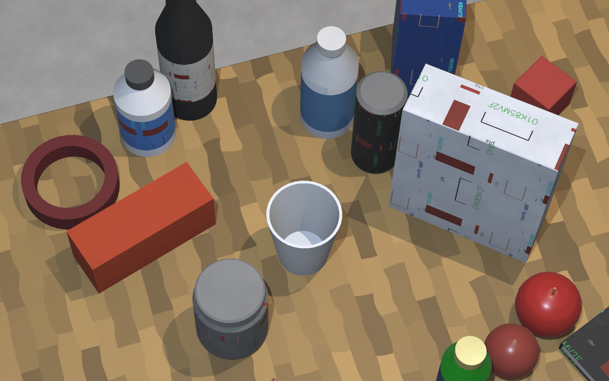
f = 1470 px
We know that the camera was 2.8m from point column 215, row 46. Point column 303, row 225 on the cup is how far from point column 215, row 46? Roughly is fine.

About 1.3m.

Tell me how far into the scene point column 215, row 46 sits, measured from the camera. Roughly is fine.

2.8m.

